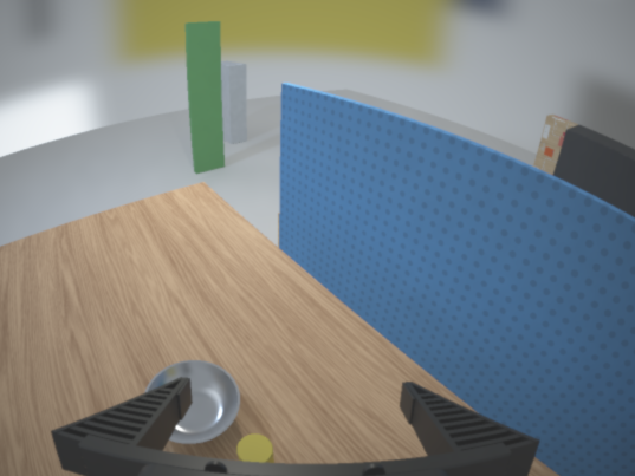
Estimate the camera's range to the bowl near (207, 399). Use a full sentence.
Along the camera's viewing axis, the bowl near (207, 399) is 39.4 cm out.

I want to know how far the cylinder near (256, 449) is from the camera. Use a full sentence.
Measured from the camera, the cylinder near (256, 449) is 29.2 cm away.

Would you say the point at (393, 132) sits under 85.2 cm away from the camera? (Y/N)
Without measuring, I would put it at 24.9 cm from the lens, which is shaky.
Y

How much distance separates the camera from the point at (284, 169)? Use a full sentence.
Seen from the camera, the point at (284, 169) lies at a depth of 104.6 cm.

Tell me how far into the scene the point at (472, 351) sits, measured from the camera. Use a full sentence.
The depth of the point at (472, 351) is 69.3 cm.

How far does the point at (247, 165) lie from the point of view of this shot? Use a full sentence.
The z-distance from the camera to the point at (247, 165) is 276.5 cm.

